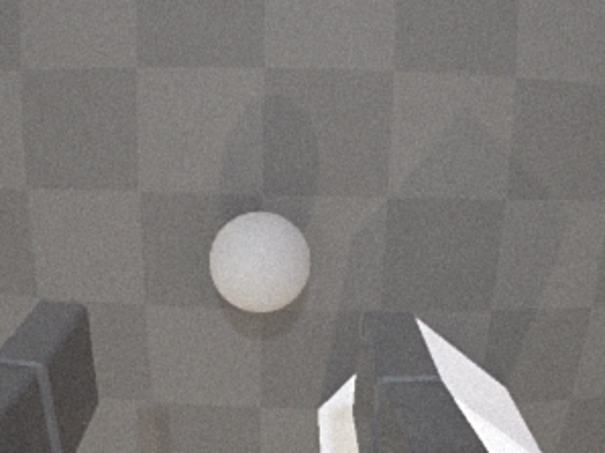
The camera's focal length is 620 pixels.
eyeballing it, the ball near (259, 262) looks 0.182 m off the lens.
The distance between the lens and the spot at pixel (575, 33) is 0.158 m.
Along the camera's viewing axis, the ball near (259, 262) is 0.15 m out.
